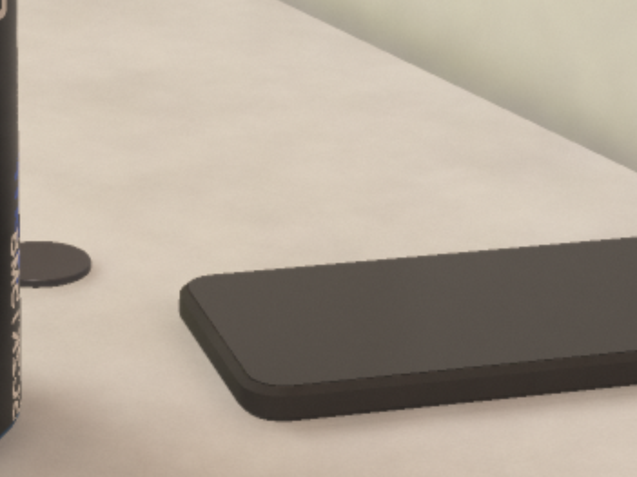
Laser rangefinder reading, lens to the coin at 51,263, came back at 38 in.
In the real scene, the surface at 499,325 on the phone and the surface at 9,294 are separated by 6.5 in, point to point.
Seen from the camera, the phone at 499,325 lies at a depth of 35.6 in.
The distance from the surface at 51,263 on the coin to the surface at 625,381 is 7.9 in.
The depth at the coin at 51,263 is 38 in.
